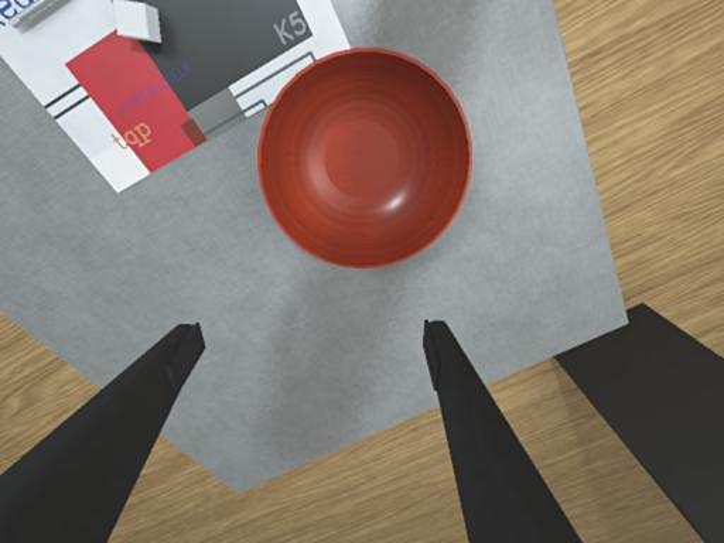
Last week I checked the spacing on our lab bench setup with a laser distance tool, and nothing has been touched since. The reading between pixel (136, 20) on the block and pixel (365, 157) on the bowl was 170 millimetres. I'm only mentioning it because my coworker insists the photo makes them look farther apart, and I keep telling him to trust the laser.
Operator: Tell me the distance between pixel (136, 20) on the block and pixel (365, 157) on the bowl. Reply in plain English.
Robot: As the crow flies, pixel (136, 20) on the block to pixel (365, 157) on the bowl is 170 millimetres.
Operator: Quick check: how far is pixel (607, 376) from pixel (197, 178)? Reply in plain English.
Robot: Taking depth into account, pixel (607, 376) and pixel (197, 178) are 1035 millimetres apart.
